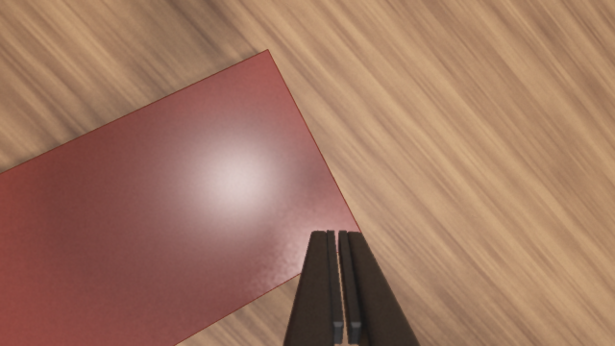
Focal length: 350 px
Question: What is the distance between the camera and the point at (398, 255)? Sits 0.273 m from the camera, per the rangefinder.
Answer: The camera is 0.273 m from the point at (398, 255).

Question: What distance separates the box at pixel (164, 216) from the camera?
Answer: The camera is 0.209 m from the box at pixel (164, 216).

